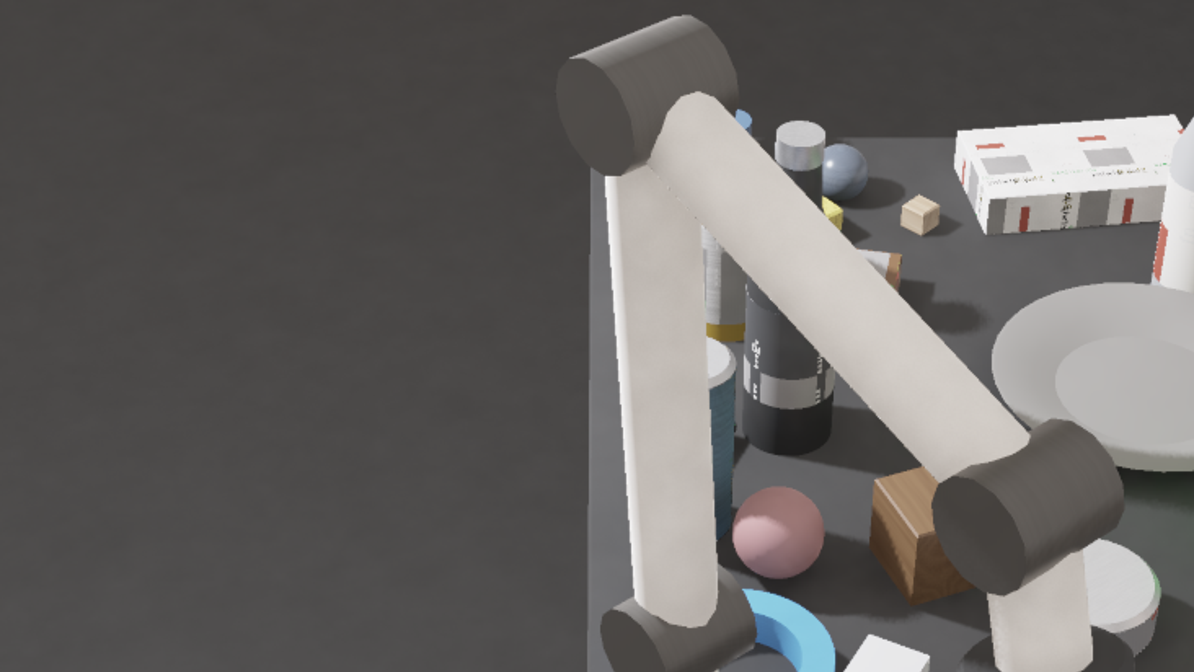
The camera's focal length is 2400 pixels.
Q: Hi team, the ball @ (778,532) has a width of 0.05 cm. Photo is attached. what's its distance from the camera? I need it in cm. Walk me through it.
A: 0.05 cm can't be right, so I'll go by the picture.
True size ≈ 5.5 cm
Opposite edges: (733, 532), (822, 532)
Apparent size = 822 - 733 = 89 px
Depth = focal length × true size / apparent size = 2400 × 5.5 / 89 = 148.3 cm
